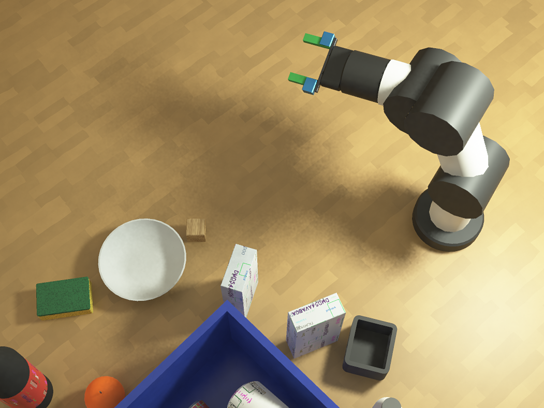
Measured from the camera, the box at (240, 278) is 129.4 centimetres away.
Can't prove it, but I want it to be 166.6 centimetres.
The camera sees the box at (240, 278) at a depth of 129.4 centimetres.
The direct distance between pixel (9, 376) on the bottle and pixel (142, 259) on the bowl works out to 37.4 centimetres.
